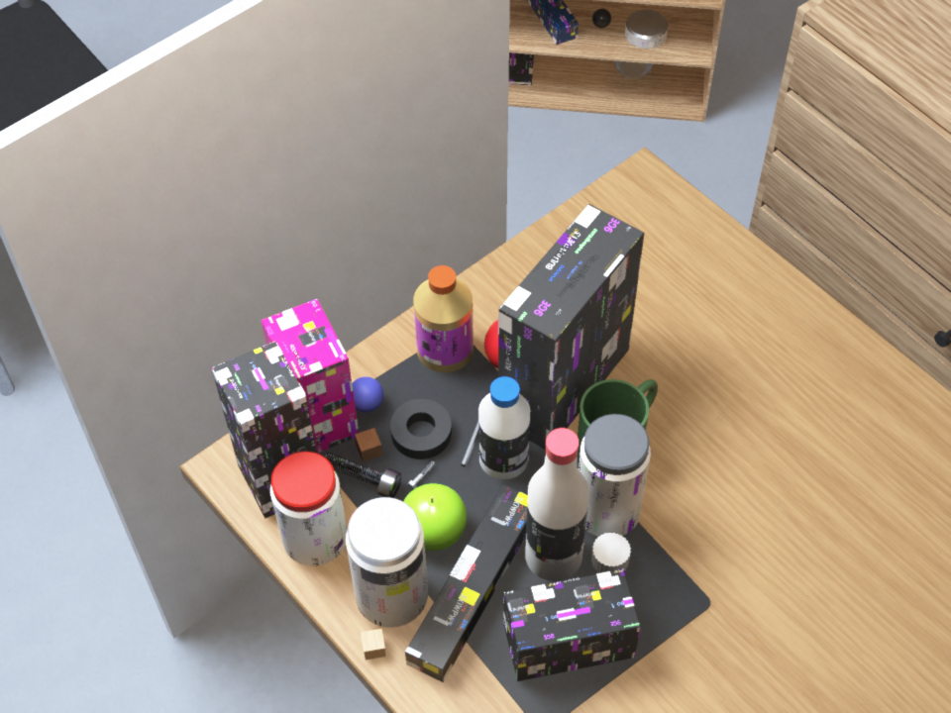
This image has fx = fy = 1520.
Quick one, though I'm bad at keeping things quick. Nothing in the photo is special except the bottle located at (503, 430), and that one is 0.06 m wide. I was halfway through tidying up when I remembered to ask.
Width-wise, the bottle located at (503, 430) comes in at 0.06 m.
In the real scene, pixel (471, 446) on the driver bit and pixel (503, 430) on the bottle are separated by 0.12 m, point to point.
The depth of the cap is 1.79 m.
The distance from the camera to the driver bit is 1.9 m.
